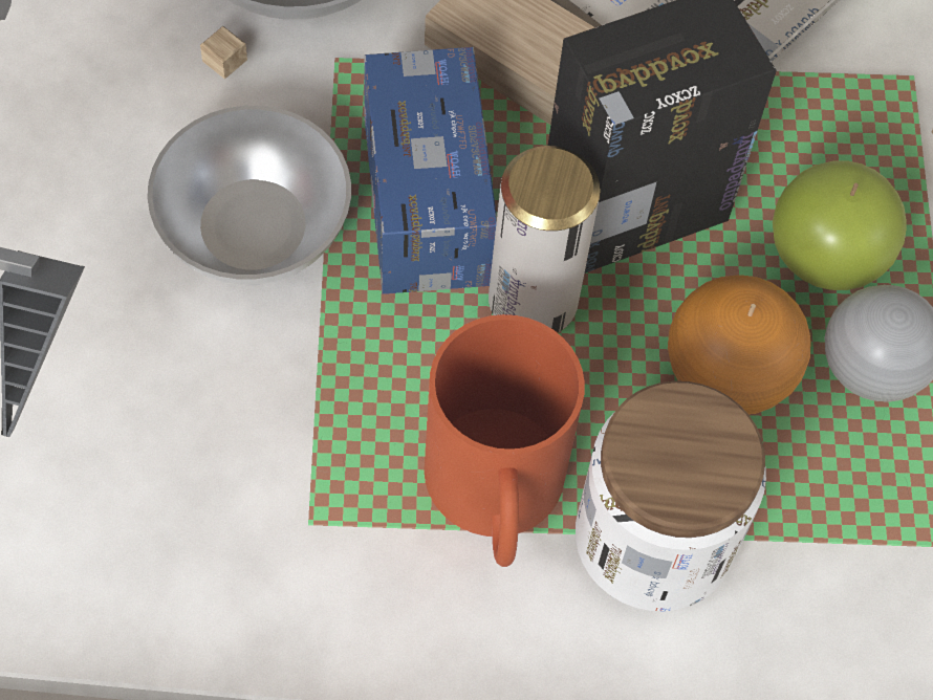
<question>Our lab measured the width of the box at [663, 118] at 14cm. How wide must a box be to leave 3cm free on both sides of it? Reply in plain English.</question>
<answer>That comes to 20cm.</answer>
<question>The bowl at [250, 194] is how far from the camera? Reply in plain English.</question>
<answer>The depth is 151cm.</answer>
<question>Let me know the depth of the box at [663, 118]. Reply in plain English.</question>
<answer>132cm.</answer>
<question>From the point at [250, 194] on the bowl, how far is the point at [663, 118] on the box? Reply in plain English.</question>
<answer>35cm</answer>
